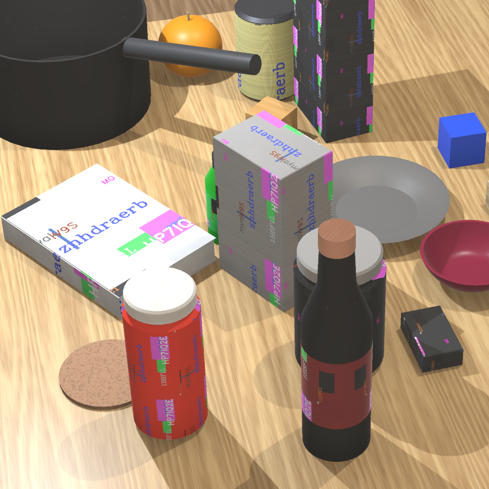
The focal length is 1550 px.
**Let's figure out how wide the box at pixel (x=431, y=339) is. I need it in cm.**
4 cm.

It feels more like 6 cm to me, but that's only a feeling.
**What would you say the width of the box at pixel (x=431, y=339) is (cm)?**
4 cm.

